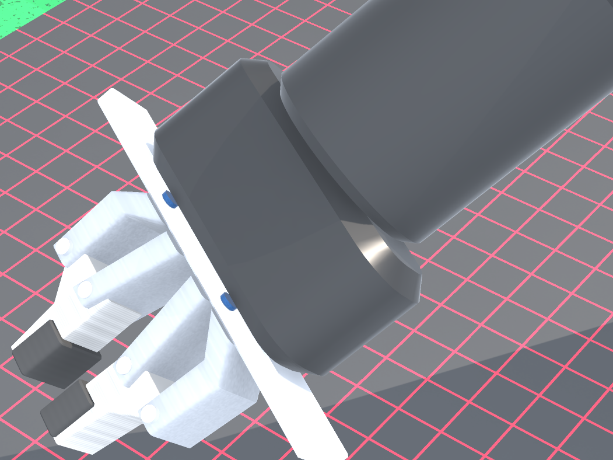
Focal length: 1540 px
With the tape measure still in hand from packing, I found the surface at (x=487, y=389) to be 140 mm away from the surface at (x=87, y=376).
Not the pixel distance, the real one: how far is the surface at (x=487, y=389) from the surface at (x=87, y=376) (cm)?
14 centimeters.
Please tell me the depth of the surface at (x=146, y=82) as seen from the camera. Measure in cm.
67.8 centimeters.
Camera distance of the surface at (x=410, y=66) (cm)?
34.7 centimeters.
